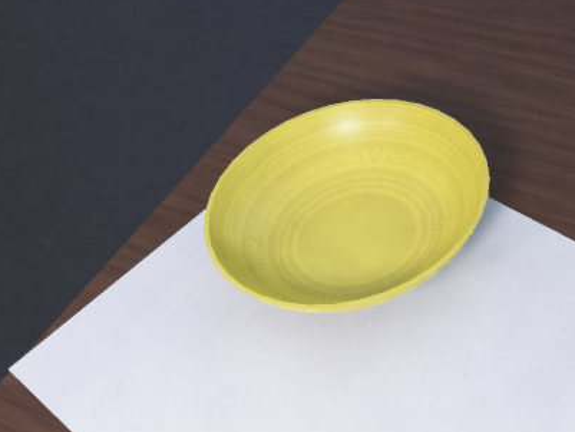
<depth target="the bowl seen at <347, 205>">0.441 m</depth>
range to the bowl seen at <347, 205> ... 0.441 m
